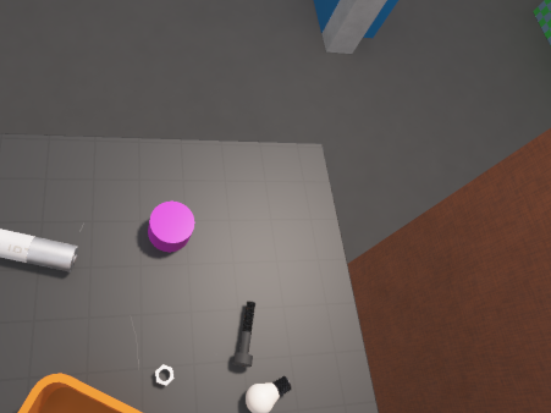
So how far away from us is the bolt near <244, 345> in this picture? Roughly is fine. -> approximately 38 cm
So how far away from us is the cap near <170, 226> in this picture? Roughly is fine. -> approximately 39 cm
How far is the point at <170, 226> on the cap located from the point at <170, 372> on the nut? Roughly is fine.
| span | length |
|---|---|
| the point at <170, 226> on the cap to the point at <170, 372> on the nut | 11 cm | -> 11 cm
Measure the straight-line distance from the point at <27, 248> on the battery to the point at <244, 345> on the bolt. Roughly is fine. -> approximately 18 cm
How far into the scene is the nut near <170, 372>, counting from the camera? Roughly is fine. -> approximately 35 cm
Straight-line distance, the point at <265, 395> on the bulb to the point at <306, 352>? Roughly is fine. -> approximately 6 cm
